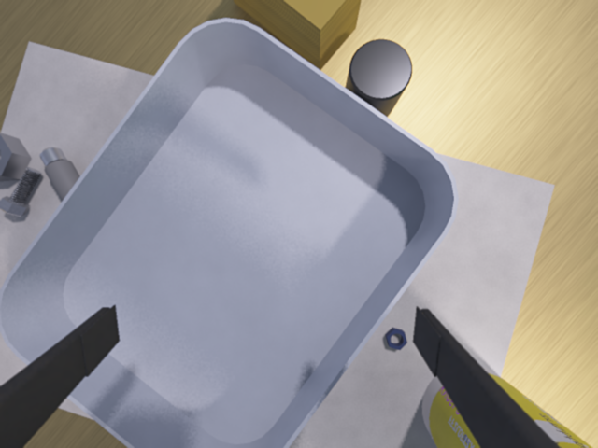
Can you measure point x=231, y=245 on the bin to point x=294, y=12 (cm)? 15.7
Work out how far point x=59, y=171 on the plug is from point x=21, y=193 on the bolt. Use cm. 3.8
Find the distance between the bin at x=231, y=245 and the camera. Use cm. 24.6
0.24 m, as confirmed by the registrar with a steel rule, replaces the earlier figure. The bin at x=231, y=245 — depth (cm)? 24
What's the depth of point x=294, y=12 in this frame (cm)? 19.9
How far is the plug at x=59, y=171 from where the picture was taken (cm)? 23.3
